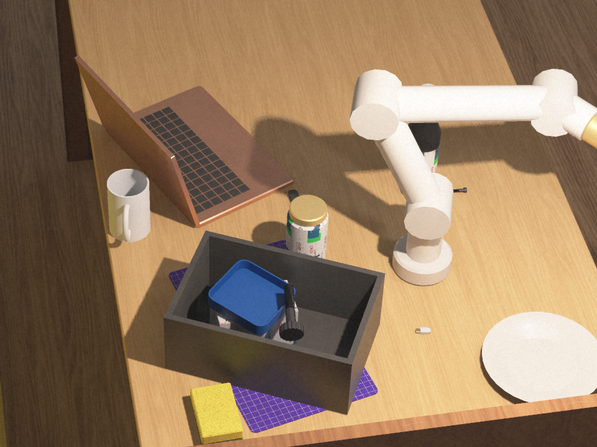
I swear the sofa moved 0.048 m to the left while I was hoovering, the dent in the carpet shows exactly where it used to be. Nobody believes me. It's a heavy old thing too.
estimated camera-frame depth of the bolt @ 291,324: 2.63 m
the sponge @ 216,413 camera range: 2.62 m
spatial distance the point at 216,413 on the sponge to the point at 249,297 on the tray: 0.2 m
